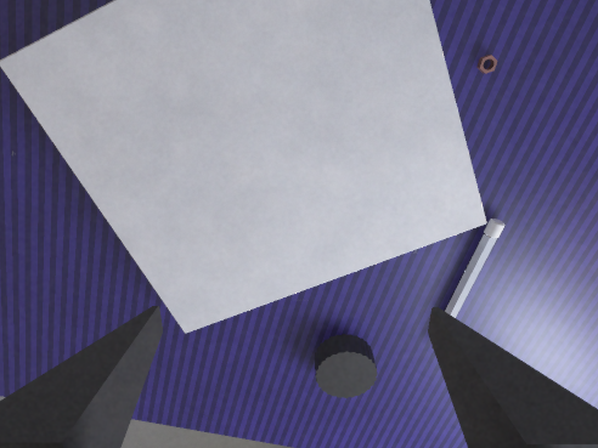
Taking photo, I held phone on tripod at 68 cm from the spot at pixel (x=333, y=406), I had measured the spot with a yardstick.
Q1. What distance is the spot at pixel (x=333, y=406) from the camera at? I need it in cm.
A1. 68 cm

